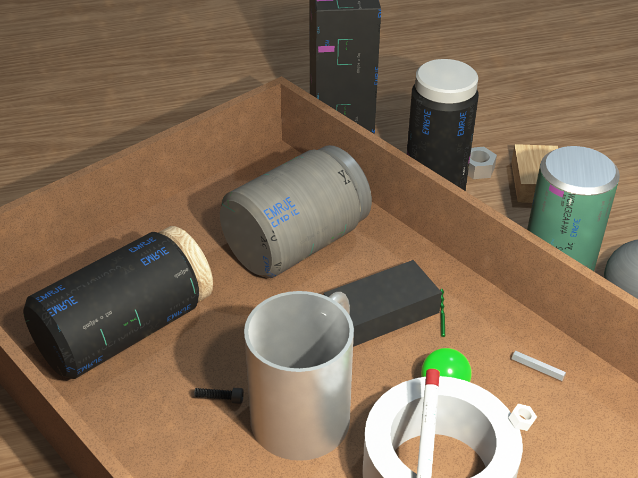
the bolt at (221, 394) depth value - 0.76 m
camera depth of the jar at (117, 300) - 0.757 m
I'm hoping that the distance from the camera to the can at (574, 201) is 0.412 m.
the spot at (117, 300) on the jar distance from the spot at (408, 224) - 0.306 m
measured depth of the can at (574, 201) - 0.789 m
